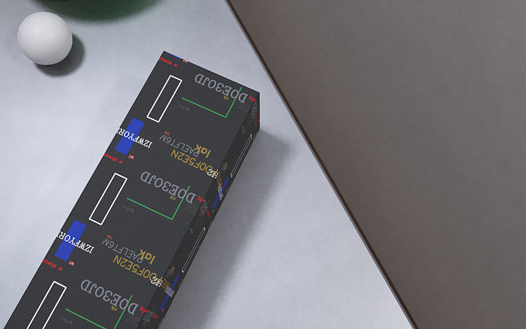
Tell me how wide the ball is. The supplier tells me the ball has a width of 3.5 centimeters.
3.5 centimeters.
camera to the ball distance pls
Roughly 43.7 centimeters.
